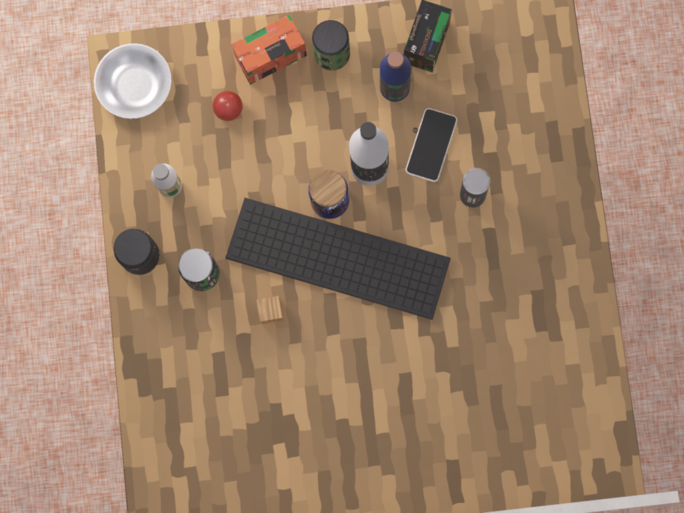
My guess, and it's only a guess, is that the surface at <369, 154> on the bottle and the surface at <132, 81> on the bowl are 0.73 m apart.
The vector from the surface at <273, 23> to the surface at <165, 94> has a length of 0.27 m.
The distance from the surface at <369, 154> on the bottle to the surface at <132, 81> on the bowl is 0.57 m.
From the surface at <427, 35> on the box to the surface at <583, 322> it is 0.65 m.
